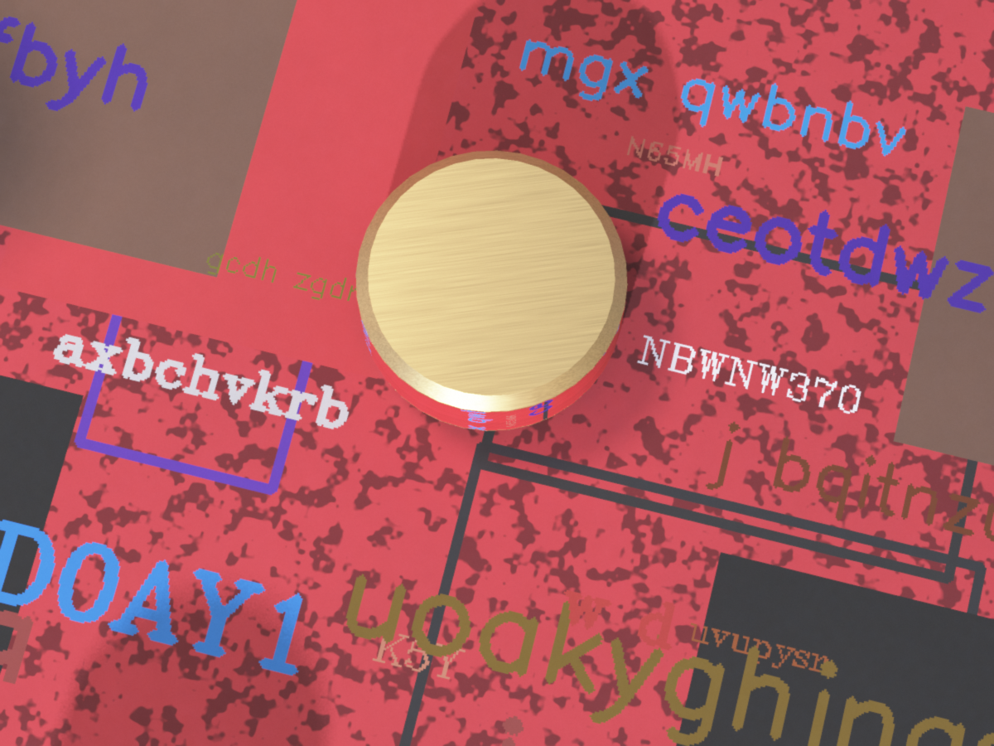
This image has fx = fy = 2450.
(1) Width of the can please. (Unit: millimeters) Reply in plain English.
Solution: Maybe 84 mm.
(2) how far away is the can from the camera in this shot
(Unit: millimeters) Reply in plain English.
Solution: I'd say 762 mm.
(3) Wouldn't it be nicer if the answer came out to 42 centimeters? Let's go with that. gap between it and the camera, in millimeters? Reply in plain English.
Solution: Estimated at 762 mm.
